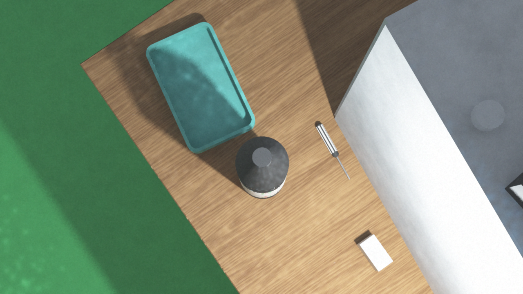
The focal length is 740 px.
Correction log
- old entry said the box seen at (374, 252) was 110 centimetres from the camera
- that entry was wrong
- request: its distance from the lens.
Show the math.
True span ≈ 3.7 cm
Edge pixels: (367, 258), (383, 247)
Span in pixels = sqrt((383 - 367)^2 + (258 - 247)^2) = 19 px
Depth = focal length * true span / span in pixels = 740 * 3.7 / 19 = 144.1 cm
